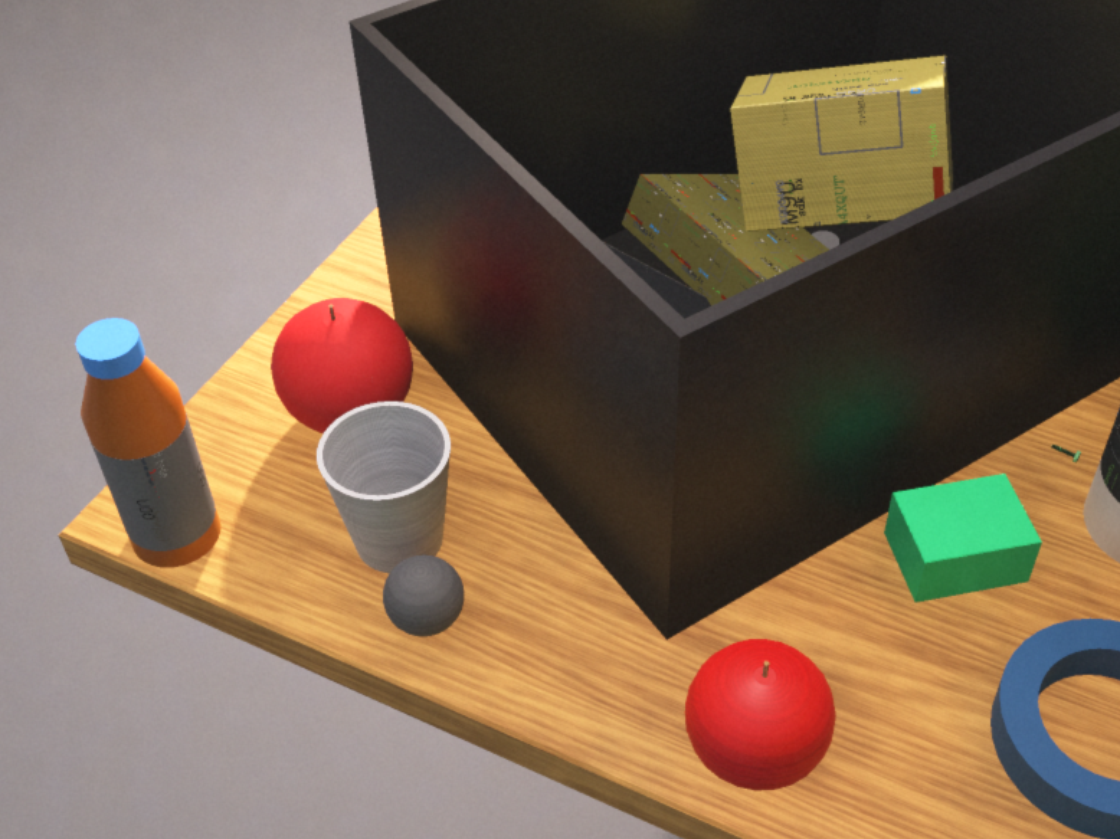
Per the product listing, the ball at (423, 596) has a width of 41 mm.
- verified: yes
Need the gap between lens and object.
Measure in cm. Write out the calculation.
Real span = 4.1 cm (from the question)
Edges: (383, 595), (464, 595)
Span in the image = 464 - 383 = 81 px
Focal length ≈ 1440 px
Depth = focal length * real span / span in the image = 1440 * 4.1 / 81 = 72.9 cm
